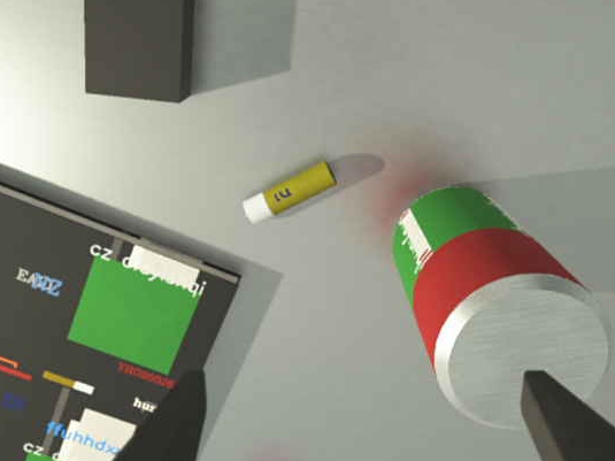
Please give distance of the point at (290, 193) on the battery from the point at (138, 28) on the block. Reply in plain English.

They're about 10.8 cm apart.

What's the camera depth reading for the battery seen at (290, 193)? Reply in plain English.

Estimated at 30.2 cm.

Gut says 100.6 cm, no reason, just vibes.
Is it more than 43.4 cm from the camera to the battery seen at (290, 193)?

Nope

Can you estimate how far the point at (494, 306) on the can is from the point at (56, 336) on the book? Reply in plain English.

Just about 24.8 cm.

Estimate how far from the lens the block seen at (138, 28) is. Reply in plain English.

Its depth is about 26.1 cm.

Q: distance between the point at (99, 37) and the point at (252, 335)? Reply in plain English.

It comes to 18.4 cm.

